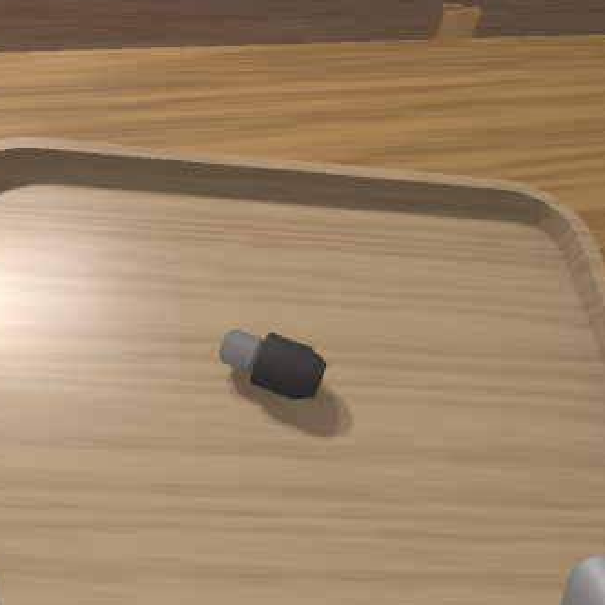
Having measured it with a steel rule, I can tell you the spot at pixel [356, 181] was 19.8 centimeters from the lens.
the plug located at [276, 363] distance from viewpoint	14.2 centimeters
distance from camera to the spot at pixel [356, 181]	19.8 centimeters
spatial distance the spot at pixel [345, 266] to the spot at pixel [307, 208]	2.8 centimeters
